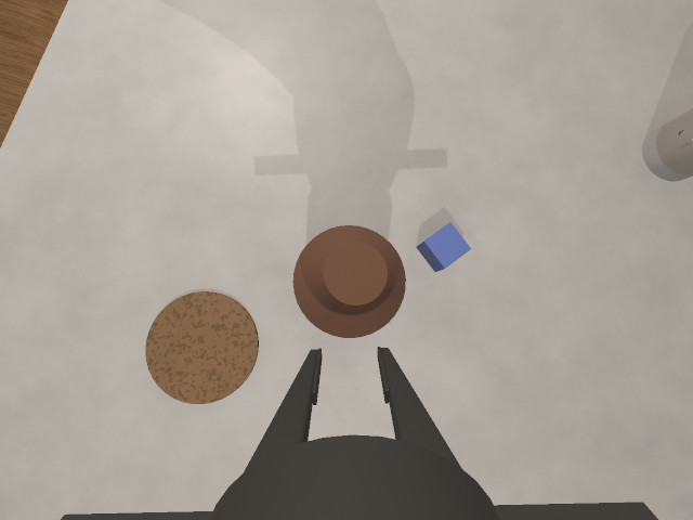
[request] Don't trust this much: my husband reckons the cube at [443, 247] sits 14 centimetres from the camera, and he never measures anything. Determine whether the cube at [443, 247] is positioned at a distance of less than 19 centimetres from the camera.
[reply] no
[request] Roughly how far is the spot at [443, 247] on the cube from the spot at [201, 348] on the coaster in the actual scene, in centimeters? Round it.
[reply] 21 centimetres
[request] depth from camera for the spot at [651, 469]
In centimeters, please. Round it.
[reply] 30 centimetres
